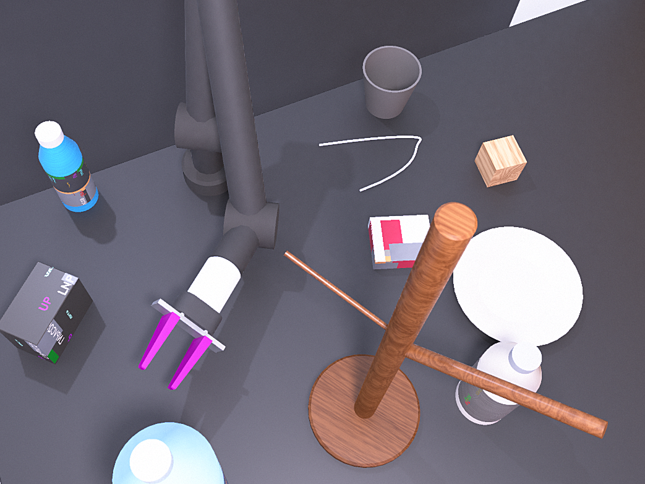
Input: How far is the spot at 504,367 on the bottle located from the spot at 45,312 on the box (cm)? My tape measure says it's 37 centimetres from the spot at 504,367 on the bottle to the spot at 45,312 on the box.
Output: 37 centimetres
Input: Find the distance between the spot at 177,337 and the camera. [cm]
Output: 63.3 centimetres
